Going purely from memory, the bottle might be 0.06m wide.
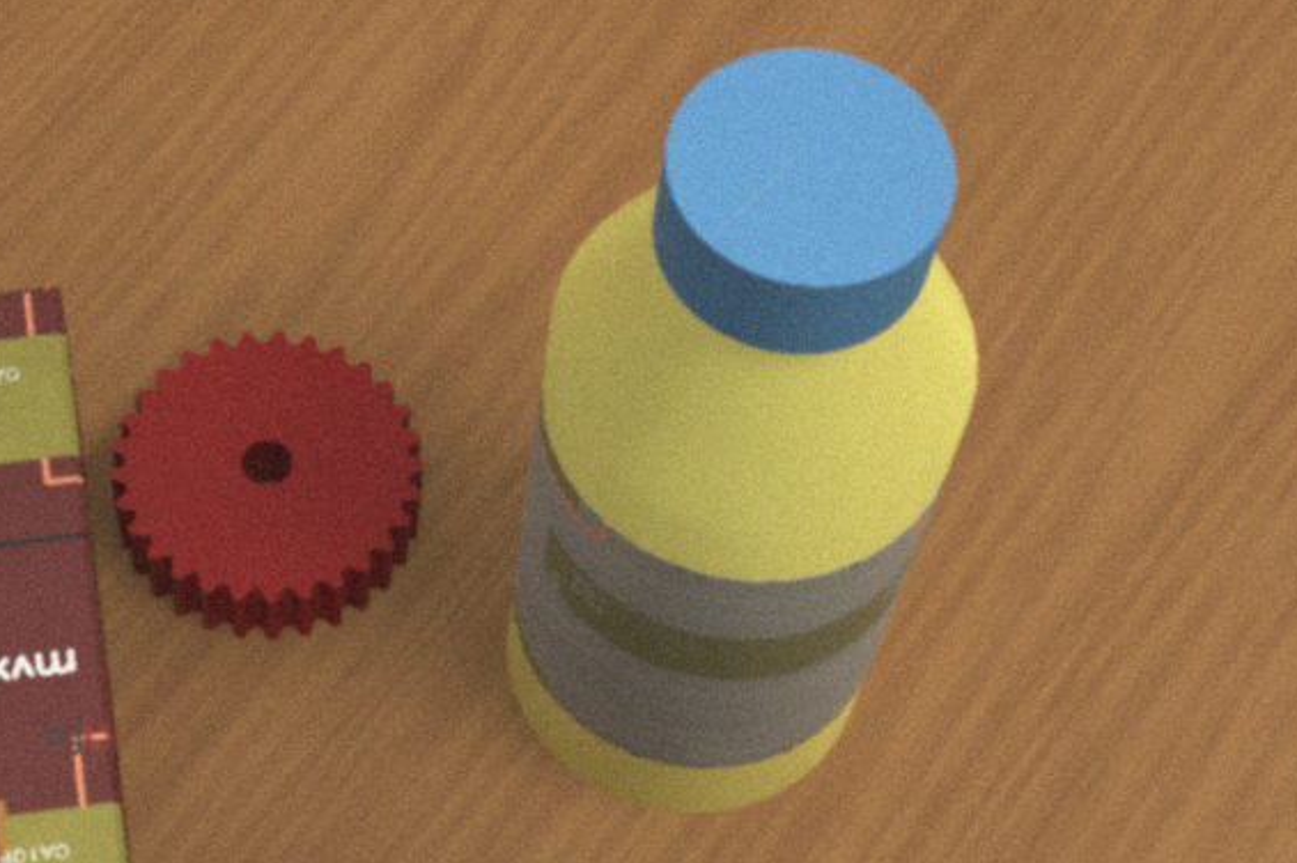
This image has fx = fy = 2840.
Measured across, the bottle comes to 0.05m.
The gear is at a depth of 0.39m.
